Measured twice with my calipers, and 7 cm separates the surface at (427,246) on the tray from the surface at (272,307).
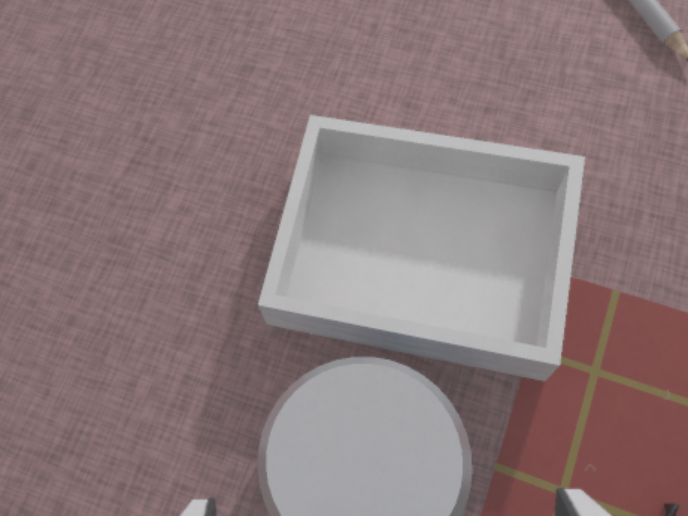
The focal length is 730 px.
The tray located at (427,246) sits 29.3 cm from the camera.
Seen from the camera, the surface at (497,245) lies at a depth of 29.2 cm.
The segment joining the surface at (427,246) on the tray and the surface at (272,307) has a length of 7 cm.
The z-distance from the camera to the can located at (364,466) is 23.5 cm.
